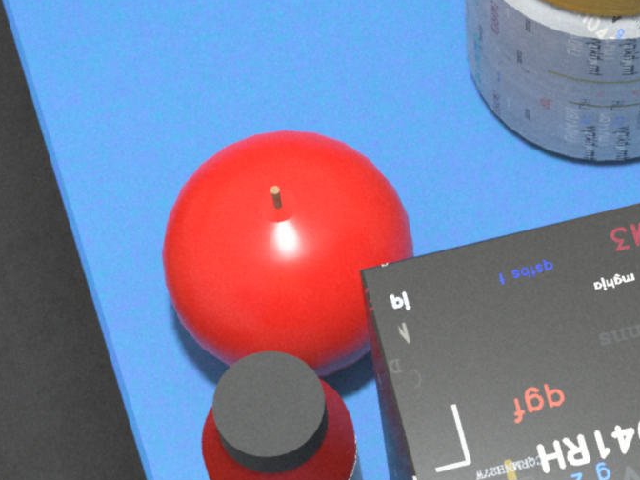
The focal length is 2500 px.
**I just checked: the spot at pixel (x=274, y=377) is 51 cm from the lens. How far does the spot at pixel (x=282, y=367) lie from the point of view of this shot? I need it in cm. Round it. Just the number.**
51

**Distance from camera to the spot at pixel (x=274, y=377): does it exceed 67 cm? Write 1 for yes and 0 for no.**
0

